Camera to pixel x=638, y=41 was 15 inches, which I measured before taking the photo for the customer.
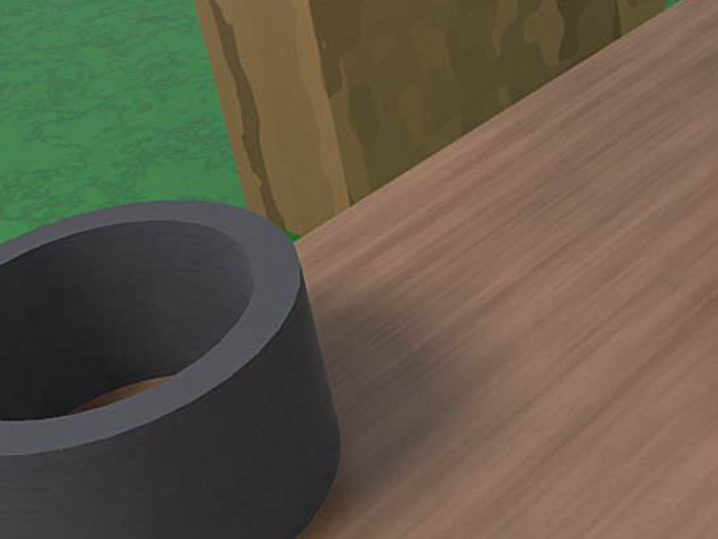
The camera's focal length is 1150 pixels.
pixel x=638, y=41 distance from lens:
15 inches
